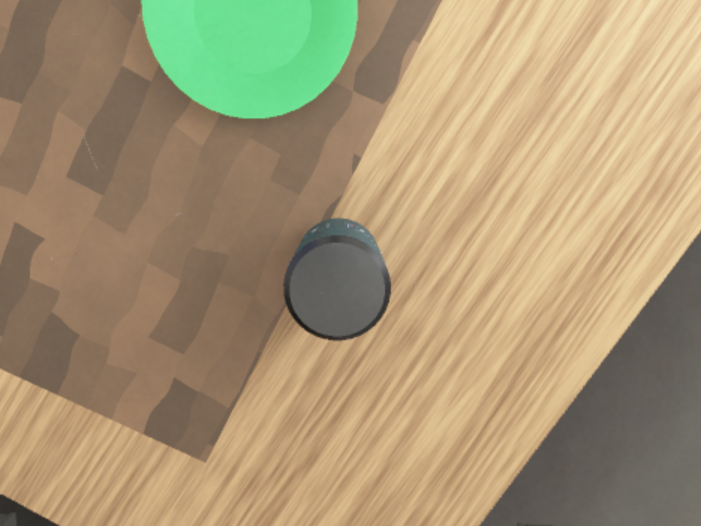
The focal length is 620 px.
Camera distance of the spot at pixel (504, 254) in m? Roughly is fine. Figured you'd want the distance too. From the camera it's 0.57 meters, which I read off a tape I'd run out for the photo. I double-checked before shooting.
0.57 meters.
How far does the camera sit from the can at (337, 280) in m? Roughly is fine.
0.43 meters.
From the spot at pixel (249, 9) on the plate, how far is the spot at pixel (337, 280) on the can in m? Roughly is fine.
0.26 meters.
